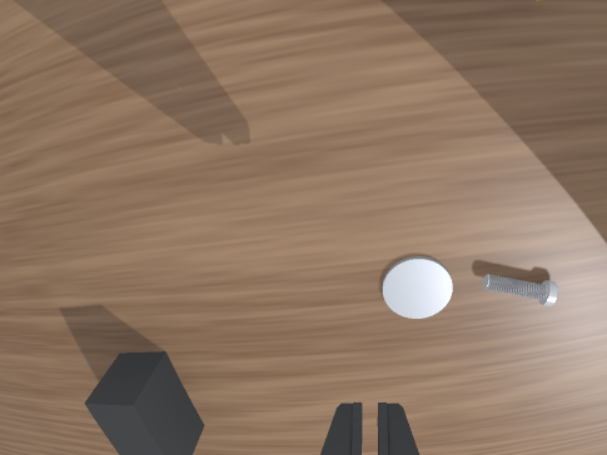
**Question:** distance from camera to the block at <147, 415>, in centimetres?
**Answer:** approximately 17.3 centimetres

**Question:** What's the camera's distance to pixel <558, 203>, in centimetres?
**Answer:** approximately 14.2 centimetres

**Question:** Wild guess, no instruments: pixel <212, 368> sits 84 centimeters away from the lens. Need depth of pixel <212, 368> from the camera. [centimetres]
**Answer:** approximately 19.7 centimetres

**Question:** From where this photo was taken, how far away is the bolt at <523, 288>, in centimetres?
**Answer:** approximately 14.9 centimetres

